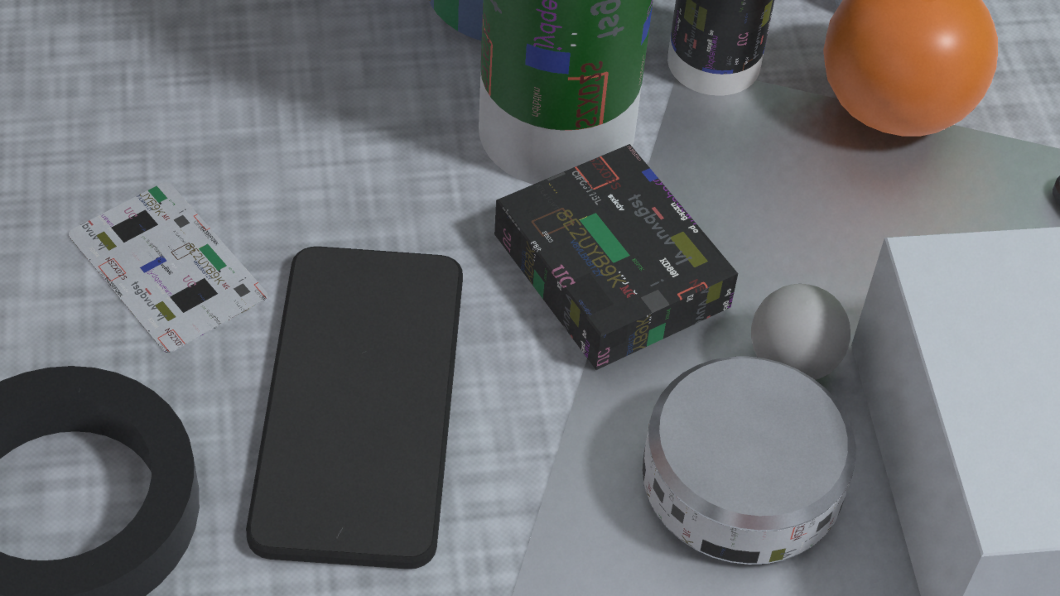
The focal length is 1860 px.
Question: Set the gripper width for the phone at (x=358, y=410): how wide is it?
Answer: 7.7 cm

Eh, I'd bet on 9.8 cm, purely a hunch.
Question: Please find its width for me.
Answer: 7.7 cm

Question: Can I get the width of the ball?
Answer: 4.1 cm

